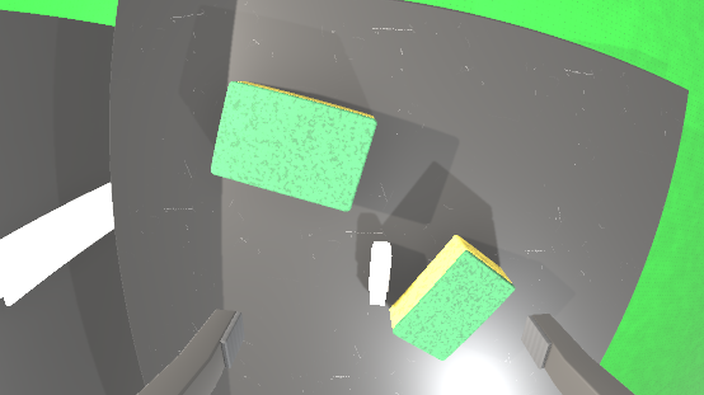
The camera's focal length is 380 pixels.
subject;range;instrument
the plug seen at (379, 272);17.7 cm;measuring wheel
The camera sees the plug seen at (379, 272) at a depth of 17.7 cm.
